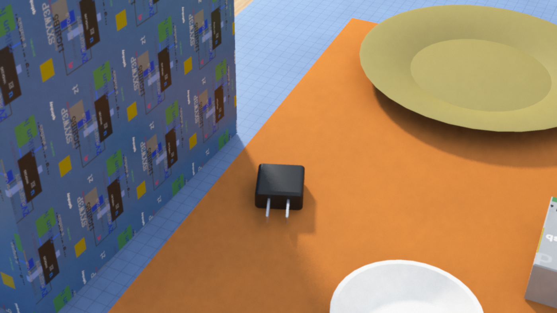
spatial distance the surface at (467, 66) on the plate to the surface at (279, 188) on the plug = 23.8 centimetres
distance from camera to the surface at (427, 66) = 68.5 centimetres
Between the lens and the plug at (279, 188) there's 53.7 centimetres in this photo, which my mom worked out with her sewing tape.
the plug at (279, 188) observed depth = 53.7 centimetres
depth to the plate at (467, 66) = 68.6 centimetres
